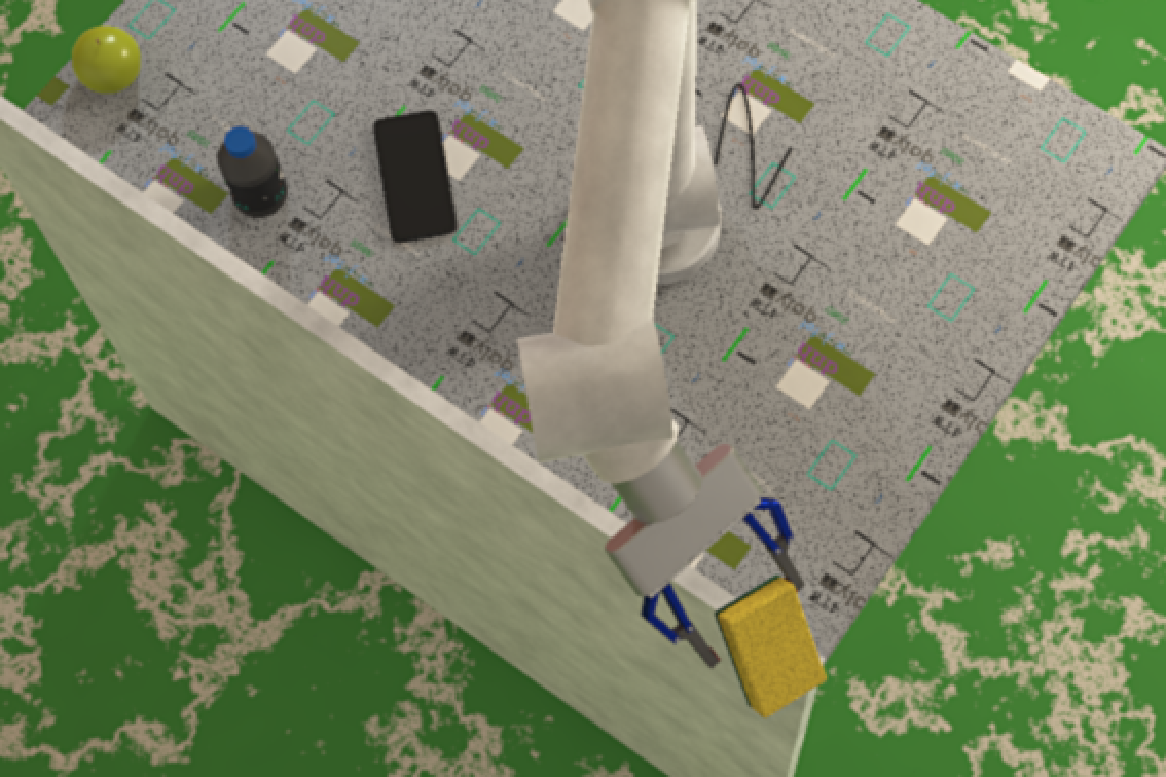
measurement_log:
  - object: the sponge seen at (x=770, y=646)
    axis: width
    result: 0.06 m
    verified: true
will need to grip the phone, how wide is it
0.05 m.
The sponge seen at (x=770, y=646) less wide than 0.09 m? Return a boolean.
True
